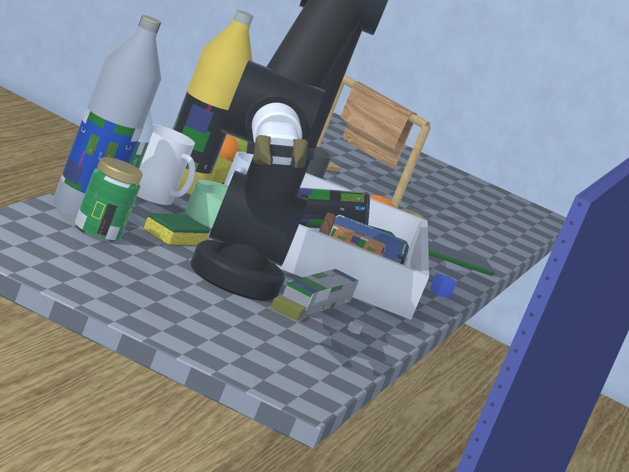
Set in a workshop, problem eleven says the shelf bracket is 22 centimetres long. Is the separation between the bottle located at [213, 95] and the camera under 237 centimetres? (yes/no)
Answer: no
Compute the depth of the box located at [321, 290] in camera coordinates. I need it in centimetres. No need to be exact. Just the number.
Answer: 298
